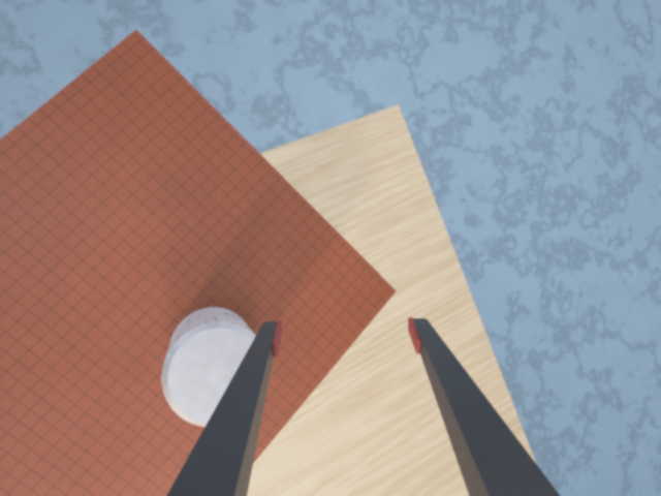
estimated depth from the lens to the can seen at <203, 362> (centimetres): 30.3
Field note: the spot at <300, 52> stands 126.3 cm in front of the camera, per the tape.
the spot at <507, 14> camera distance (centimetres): 148.4
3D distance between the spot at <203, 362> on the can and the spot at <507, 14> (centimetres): 162.1
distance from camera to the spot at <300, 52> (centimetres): 126.3
